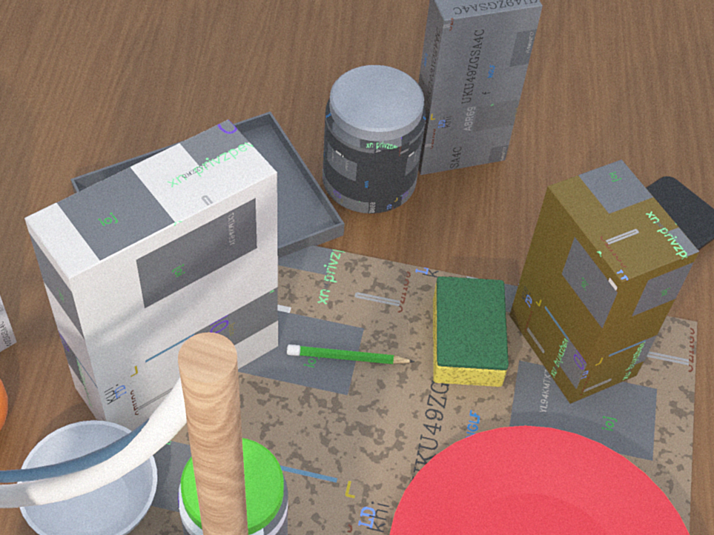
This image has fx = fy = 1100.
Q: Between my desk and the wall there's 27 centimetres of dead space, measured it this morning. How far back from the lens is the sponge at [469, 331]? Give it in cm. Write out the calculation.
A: Physical span: about 5.8 cm
Edges: (433, 331), (506, 331)
Span in the image = 506 - 433 = 73 px
Depth = focal length * physical span / span in the image = 1100 * 5.8 / 73 = 87.4 cm
